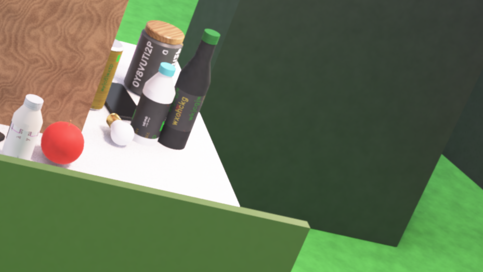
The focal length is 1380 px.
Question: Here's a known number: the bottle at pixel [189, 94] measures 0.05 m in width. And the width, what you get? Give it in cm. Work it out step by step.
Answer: Actual span = 5.0 cm, as given
Answer: 5.0 cm
